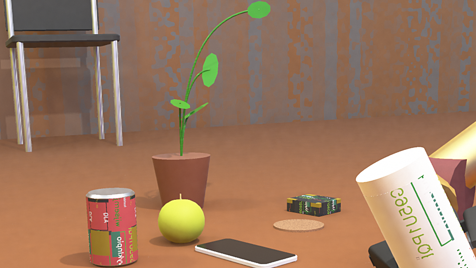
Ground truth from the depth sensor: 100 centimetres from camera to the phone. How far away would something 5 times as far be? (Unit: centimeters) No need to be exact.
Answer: Going by the figure you gave, it's 500 centimetres.
